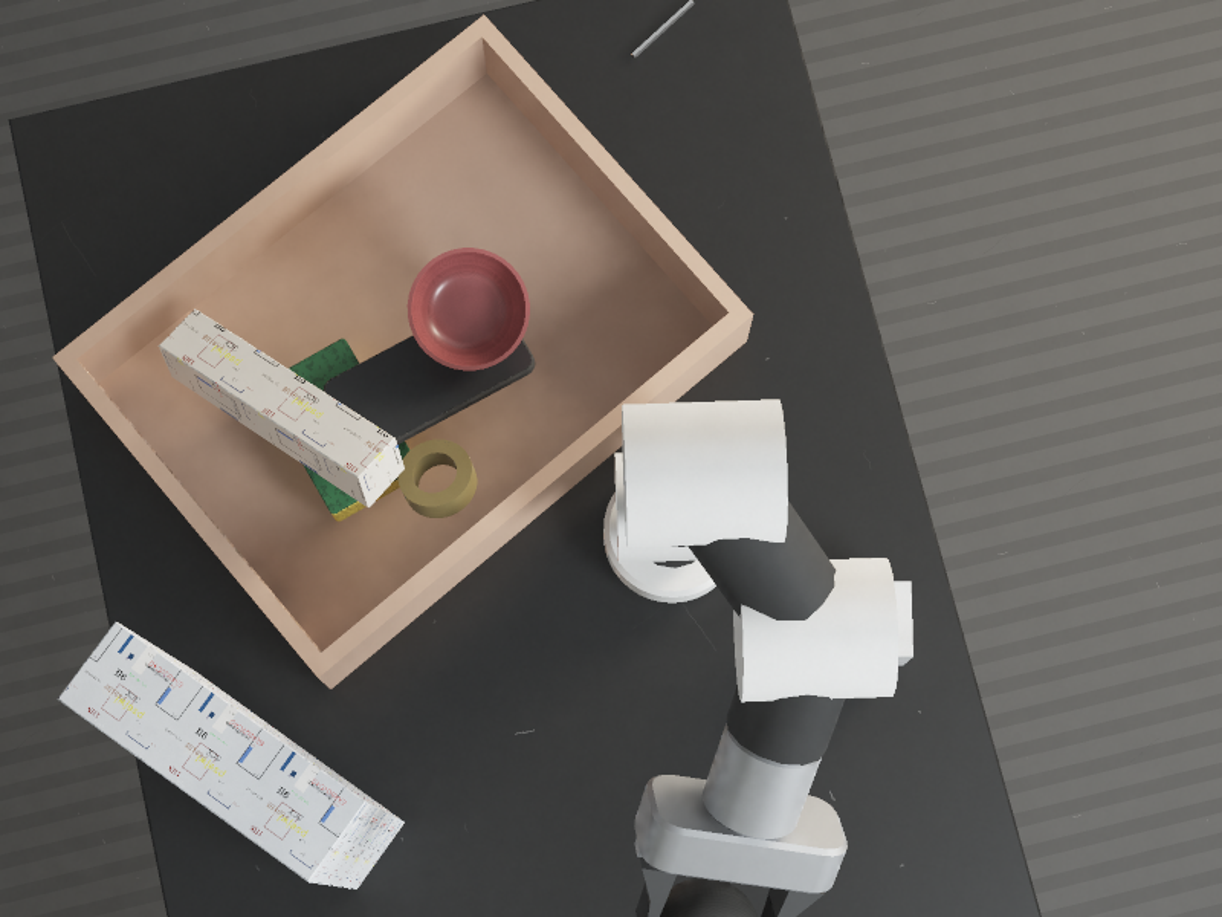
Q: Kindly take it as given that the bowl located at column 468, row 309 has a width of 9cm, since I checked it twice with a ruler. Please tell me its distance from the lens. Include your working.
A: Physical span ≈ 9.0 cm (given)
Edges: (408, 308), (529, 308)
Span in the image = 529 - 408 = 121 px
Focal length ≈ 2240 px
Depth = focal length · physical span / span in the image = 2240 · 9.0 / 121 = 166.6 cm
